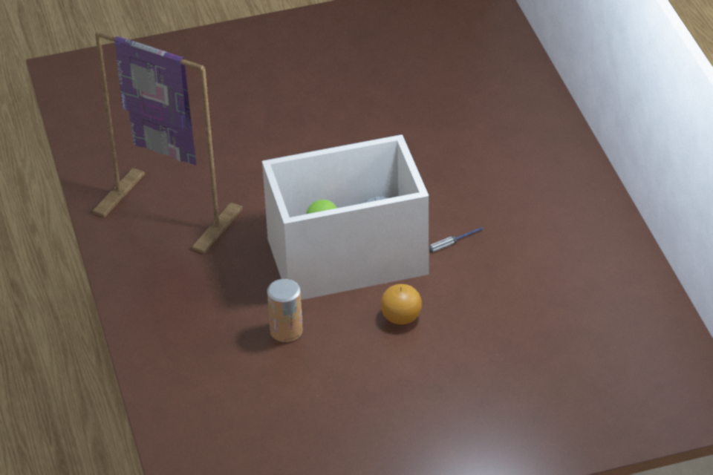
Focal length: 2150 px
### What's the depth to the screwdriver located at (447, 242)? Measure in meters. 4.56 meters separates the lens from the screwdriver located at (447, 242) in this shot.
4.56 meters

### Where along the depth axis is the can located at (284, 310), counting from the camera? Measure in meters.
about 4.31 meters

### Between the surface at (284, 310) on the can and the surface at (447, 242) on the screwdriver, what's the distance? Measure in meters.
about 0.44 meters

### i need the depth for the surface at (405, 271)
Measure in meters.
about 4.48 meters

